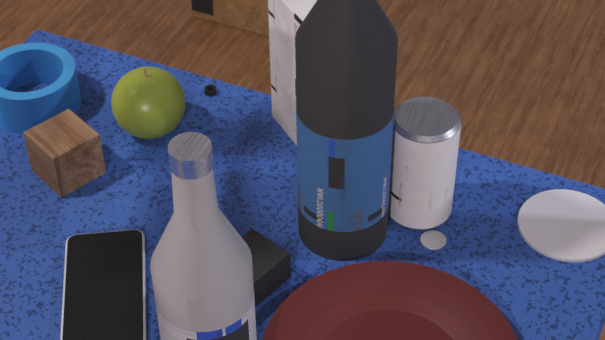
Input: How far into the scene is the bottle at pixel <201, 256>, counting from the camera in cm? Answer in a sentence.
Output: The camera is 83.2 centimetres from the bottle at pixel <201, 256>.
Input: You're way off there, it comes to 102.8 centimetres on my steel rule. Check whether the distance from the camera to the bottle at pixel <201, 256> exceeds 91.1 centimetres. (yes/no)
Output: yes
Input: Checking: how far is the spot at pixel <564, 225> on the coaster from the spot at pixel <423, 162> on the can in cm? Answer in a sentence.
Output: I get 20.9 centimetres.
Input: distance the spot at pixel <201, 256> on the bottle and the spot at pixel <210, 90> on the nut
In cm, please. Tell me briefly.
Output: 63 centimetres
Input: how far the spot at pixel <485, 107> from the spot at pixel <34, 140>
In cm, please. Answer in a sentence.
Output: It comes to 191.5 centimetres.
